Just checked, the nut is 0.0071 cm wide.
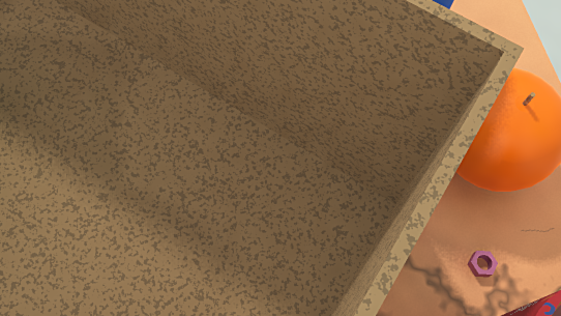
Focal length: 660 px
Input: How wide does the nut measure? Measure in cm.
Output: 0.0071 cm can't be right. It looks like about 1.4 cm.
